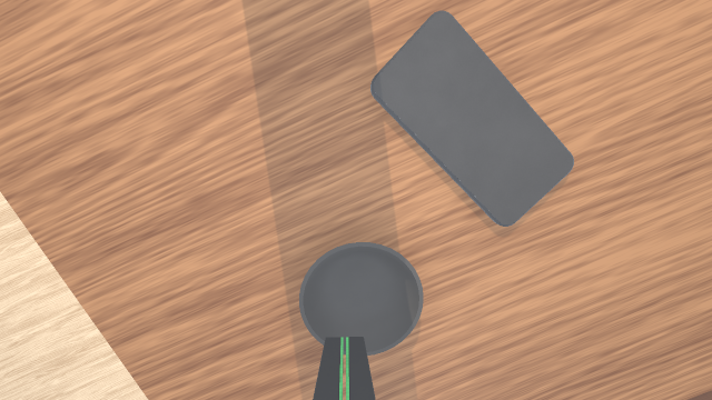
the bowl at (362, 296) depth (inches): 9
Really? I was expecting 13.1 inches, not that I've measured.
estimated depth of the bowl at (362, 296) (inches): 9
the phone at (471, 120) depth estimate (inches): 7.9
